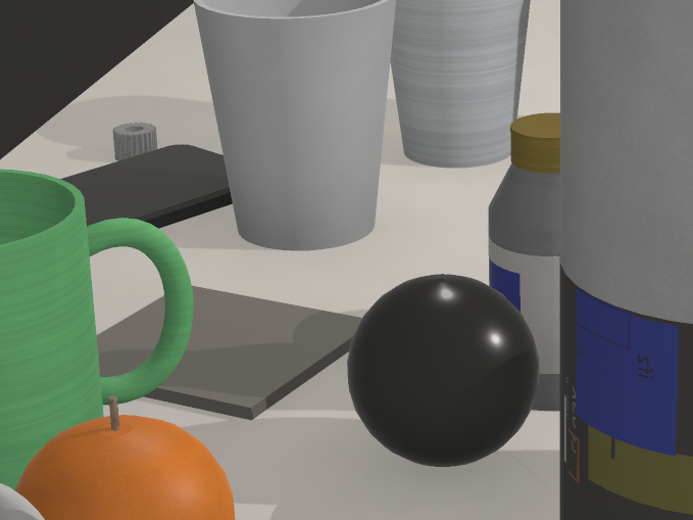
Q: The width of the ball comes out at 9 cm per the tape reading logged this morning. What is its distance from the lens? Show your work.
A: Real size = 9.0 cm (as stated)
Edges: (375, 302), (510, 437)
Size in pixels = sqrt((510 - 375)**2 + (437 - 302)**2) = 191 px
Focal length ~ 2240 px
Distance = focal length * real size / size in pixels = 2240 * 9.0 / 191 = 105.5 cm
